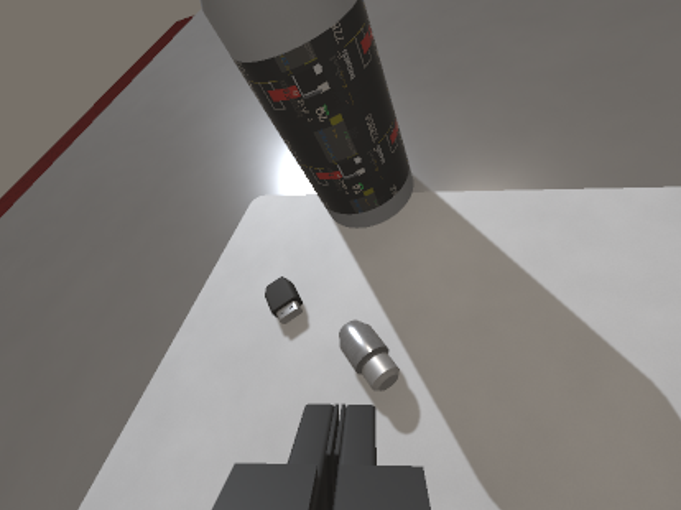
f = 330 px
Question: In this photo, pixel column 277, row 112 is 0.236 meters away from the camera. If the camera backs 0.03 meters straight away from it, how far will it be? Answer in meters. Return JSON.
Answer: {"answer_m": 0.266}

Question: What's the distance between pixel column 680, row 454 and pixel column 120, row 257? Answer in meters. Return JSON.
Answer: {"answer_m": 0.558}

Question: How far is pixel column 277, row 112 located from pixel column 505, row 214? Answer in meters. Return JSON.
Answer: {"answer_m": 0.193}

